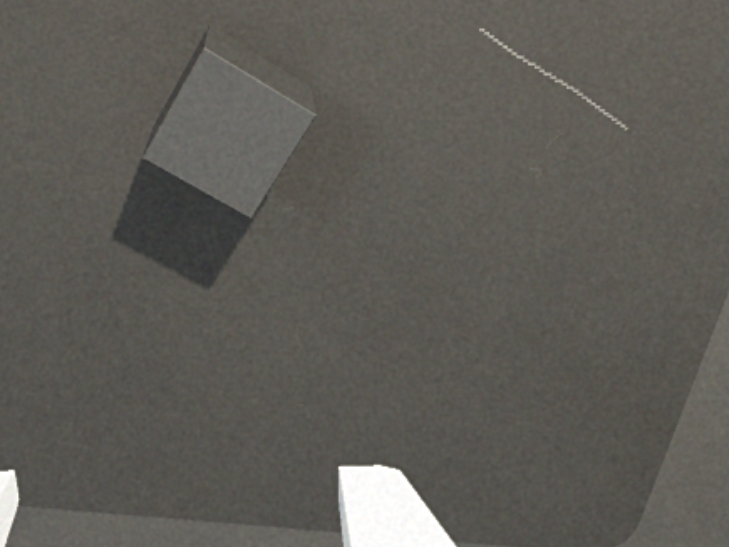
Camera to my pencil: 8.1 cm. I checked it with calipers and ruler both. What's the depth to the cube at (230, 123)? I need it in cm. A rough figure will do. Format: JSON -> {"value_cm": 20}
